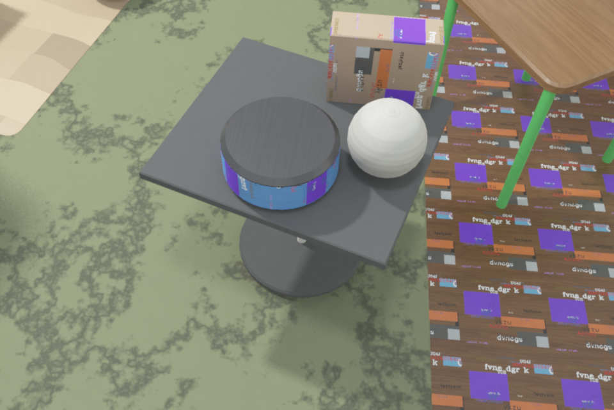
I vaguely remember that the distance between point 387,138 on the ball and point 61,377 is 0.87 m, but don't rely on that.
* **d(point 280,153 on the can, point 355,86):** 0.103 m
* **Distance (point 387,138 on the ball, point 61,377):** 0.337 m
